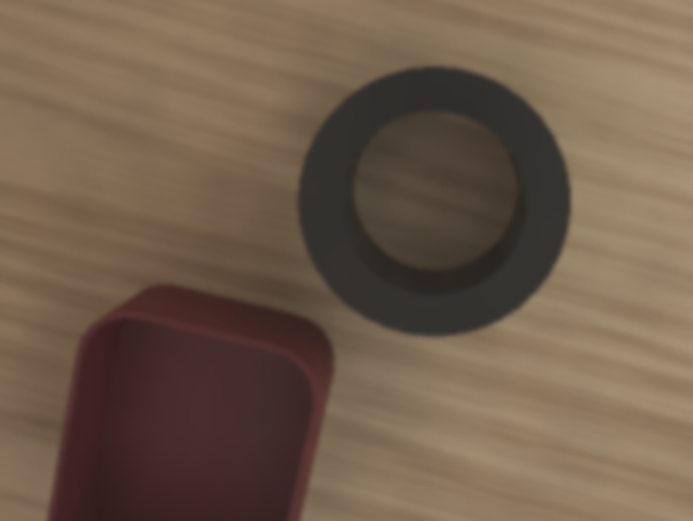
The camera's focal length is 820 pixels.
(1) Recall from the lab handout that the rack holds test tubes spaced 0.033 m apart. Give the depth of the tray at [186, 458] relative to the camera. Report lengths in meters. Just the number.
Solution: 0.422
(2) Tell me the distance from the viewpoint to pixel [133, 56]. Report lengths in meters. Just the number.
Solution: 0.385
